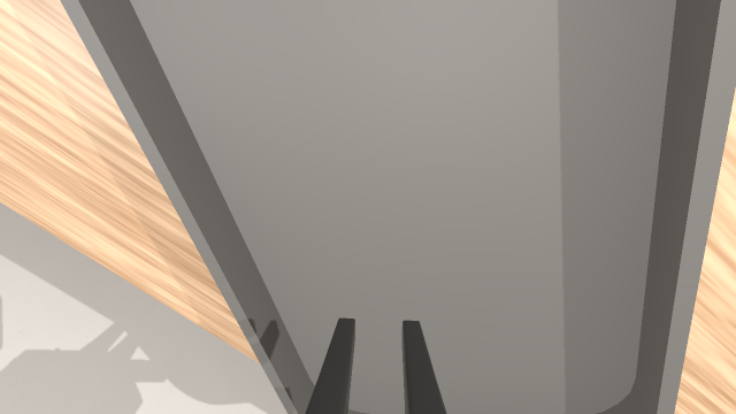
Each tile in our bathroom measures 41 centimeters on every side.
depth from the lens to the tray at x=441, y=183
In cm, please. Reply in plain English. The distance from the camera to the tray at x=441, y=183 is 16.1 centimeters.
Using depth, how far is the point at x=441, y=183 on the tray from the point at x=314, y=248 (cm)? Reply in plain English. A straight line from the point at x=441, y=183 on the tray to the point at x=314, y=248 would be 6.9 centimeters long.
